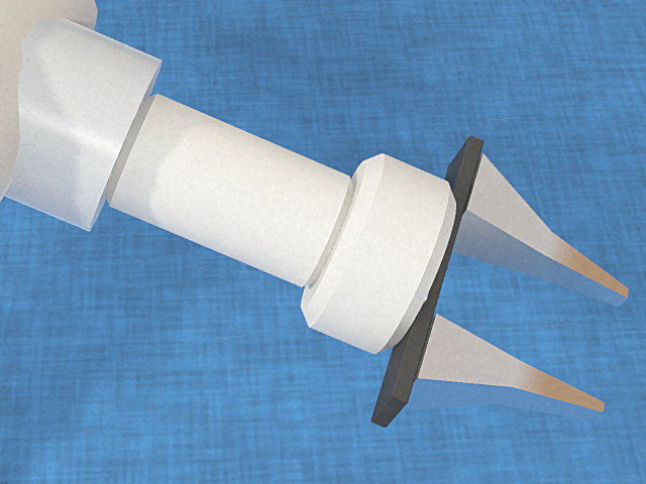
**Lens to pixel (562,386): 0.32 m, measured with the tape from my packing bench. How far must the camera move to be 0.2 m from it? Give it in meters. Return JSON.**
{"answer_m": 0.12}

